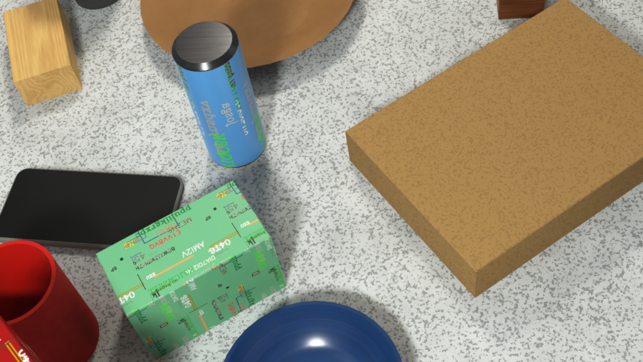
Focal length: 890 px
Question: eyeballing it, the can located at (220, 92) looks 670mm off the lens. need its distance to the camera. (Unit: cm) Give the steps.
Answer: Physical span ≈ 5.1 cm
Edges: (190, 104), (250, 84)
Span in the image = √((250 - 190)² + (104 - 84)²) = 63 px
Distance from the camera = focal length × physical span / span in the image = 890 × 5.1 / 63 = 72.0 cm
